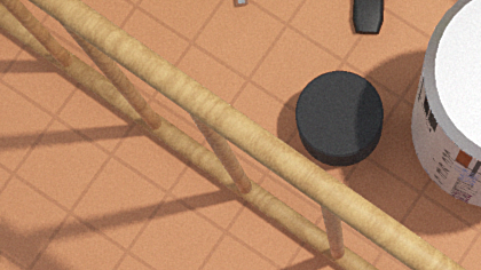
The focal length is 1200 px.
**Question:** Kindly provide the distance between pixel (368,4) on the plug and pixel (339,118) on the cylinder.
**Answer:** roughly 6.3 cm

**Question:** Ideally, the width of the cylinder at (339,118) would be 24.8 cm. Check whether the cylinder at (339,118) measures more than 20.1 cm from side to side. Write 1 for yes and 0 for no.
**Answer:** 0

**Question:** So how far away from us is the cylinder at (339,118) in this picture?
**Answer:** Close to 52.3 cm.

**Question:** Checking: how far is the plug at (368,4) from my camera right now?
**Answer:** 55.4 cm from the camera.

